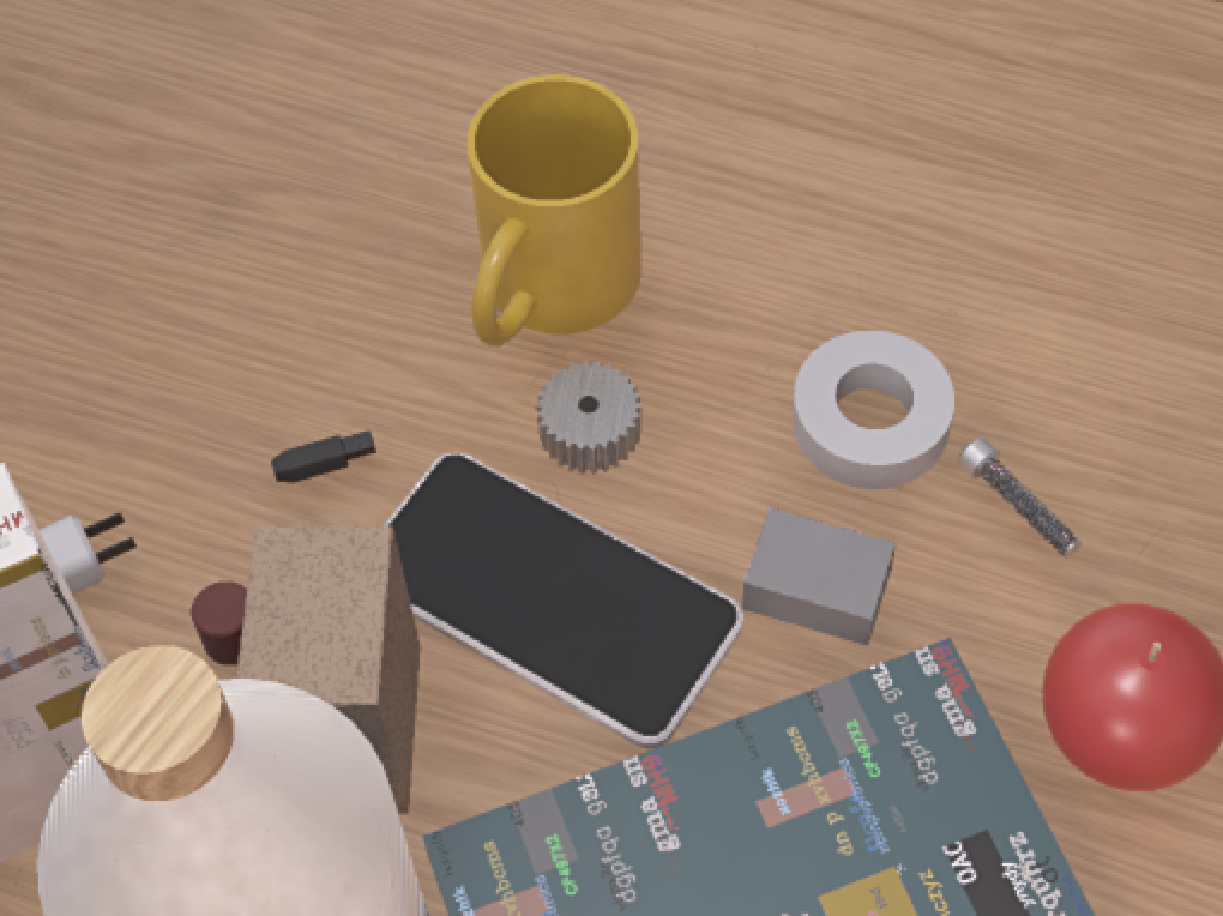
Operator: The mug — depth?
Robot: 83.7 cm
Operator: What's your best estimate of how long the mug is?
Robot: 10.8 cm
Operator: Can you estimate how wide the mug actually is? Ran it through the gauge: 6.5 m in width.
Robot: I think there's been a mix-up: it looks like 6.5 cm, not 6.5 m.
